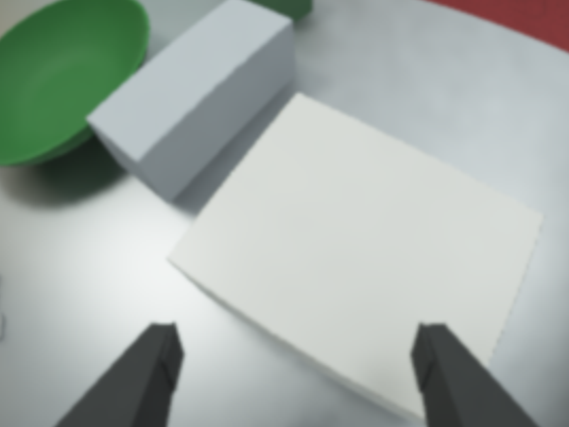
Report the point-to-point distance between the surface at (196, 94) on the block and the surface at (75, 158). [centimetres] 12
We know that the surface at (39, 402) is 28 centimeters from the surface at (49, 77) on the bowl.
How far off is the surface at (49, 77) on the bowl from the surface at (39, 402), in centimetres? 28
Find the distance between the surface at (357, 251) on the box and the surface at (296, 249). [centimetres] 3
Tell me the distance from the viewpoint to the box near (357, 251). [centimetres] 17
